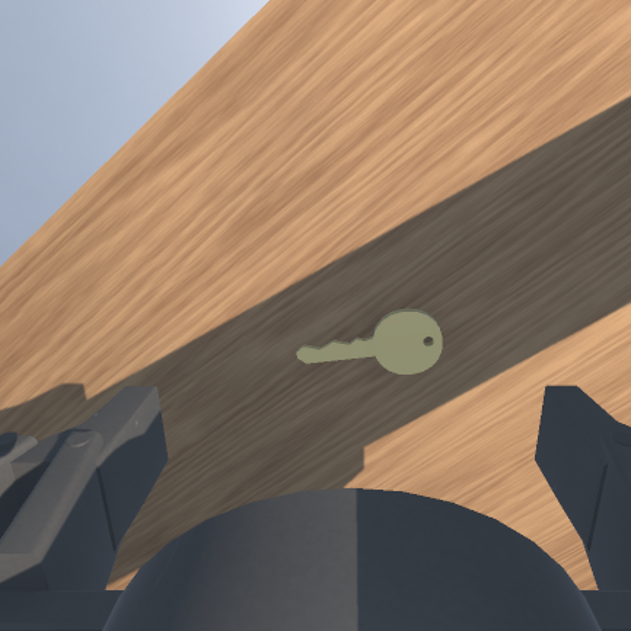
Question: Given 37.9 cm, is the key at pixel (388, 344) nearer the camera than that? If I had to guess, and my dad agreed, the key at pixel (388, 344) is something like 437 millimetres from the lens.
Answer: yes

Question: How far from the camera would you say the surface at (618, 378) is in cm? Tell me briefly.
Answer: Seen from the camera, the surface at (618, 378) lies at a depth of 17.6 cm.

